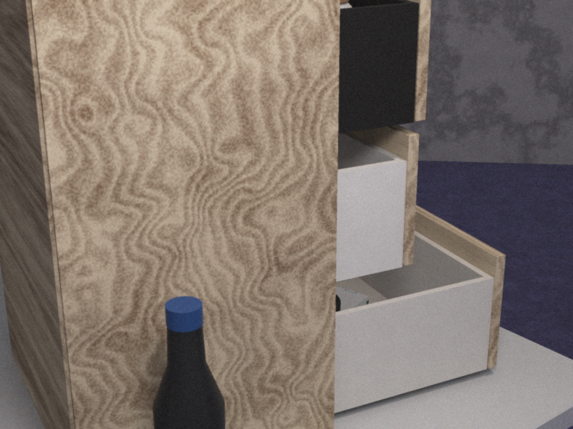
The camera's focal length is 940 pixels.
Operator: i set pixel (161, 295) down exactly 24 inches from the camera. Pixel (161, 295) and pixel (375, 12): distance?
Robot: Straight line: 9 inches.
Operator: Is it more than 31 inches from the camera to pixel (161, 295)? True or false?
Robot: False
